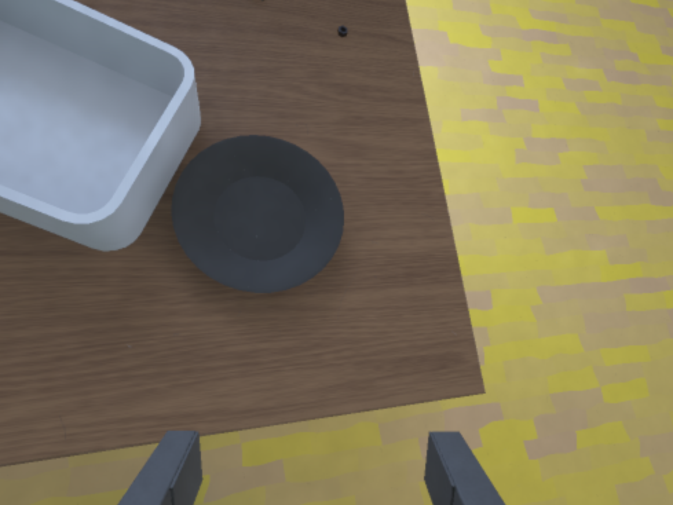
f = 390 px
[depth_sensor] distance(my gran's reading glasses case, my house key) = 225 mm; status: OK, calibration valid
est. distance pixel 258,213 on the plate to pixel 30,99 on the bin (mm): 205
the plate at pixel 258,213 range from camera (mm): 335
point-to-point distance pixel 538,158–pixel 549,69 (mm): 452
